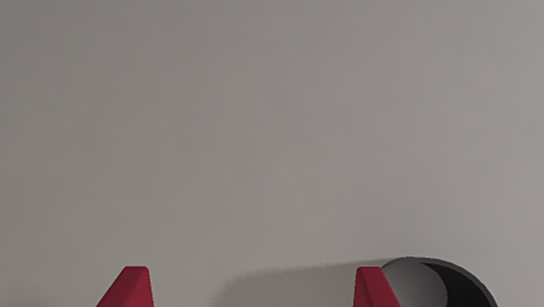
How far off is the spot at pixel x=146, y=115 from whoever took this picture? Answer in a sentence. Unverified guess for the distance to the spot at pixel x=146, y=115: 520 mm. The depth is 359 mm.
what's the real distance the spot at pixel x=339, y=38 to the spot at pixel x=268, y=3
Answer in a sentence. It comes to 63 mm.
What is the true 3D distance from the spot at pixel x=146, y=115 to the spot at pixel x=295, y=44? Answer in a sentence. My estimate is 136 mm.
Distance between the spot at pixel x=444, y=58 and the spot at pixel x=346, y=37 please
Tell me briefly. 73 mm
